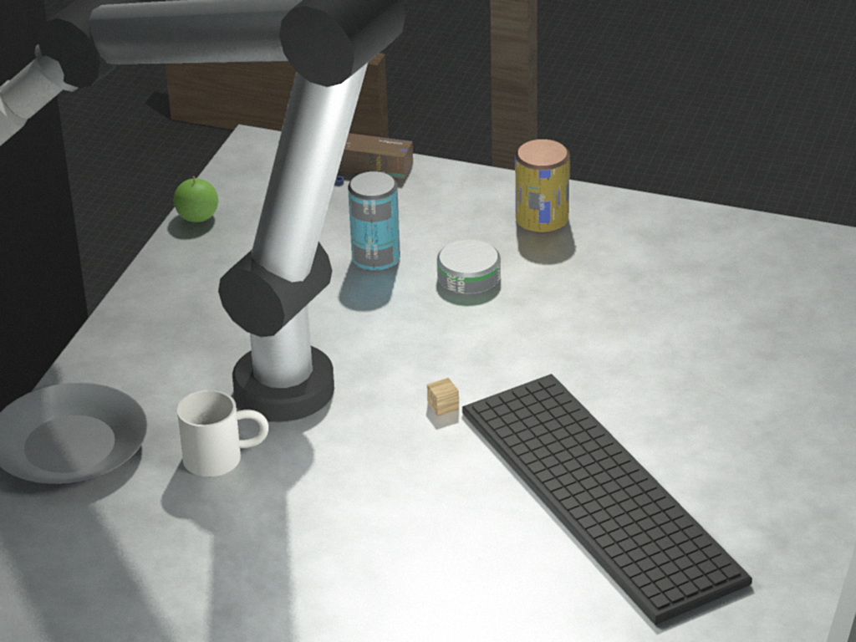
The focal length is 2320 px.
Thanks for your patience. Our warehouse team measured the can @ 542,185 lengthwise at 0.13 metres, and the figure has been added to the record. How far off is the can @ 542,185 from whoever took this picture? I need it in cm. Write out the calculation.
Real size = 13.0 cm (from the question)
Edges: (542, 140), (542, 232)
Size in the image = 232 - 140 = 92 px
Depth = focal length * real size / size in the image = 2320 * 13.0 / 92 = 327.8 cm
